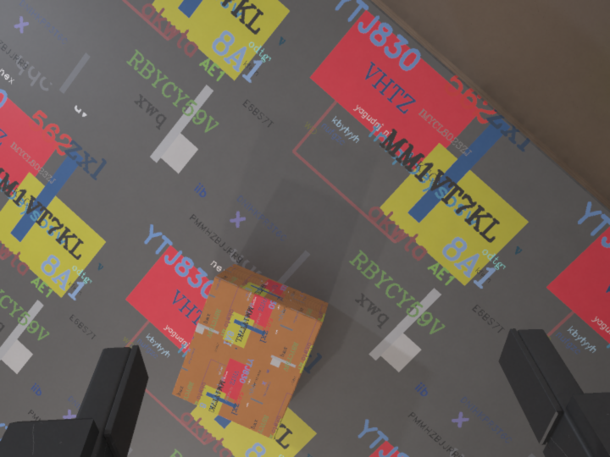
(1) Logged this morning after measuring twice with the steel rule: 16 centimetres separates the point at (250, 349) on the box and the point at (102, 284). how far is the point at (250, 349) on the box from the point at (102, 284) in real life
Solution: 16 centimetres
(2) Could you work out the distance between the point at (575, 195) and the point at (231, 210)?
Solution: about 27 centimetres
